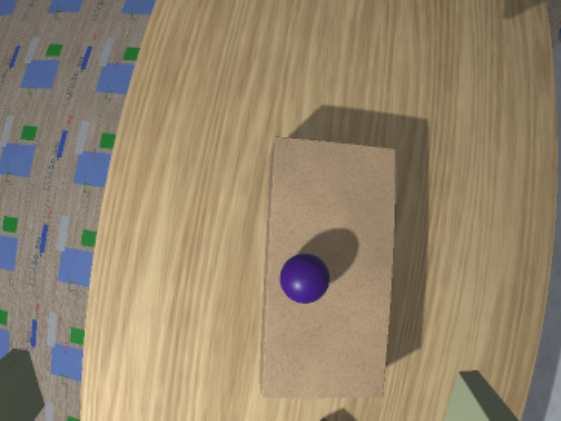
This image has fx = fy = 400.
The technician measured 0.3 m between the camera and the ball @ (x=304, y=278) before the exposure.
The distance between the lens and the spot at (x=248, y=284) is 0.39 m.
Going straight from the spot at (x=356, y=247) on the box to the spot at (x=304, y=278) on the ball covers 0.07 m.
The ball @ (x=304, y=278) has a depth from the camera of 0.3 m.
